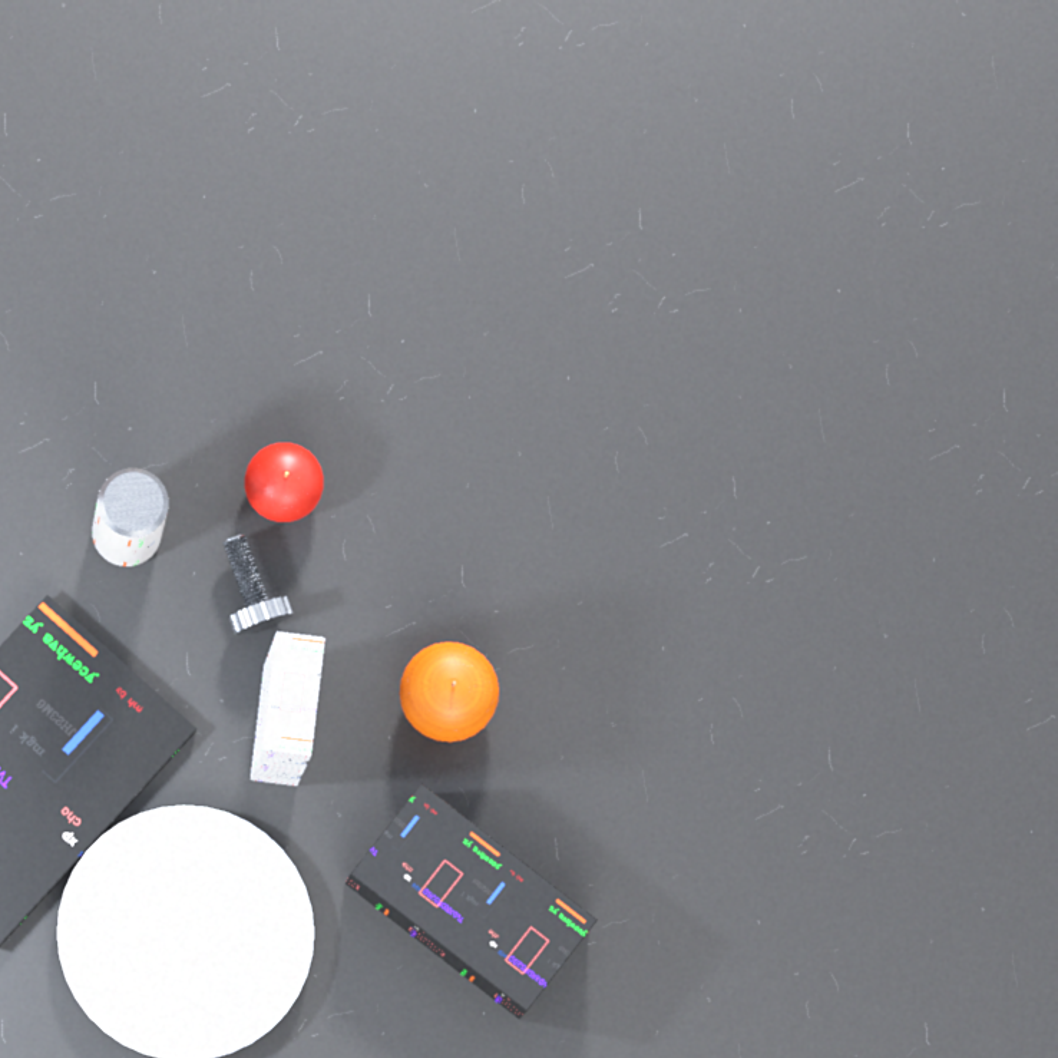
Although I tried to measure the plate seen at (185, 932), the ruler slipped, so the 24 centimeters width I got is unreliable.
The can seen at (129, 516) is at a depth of 490 centimeters.
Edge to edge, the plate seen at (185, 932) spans 19 centimeters.
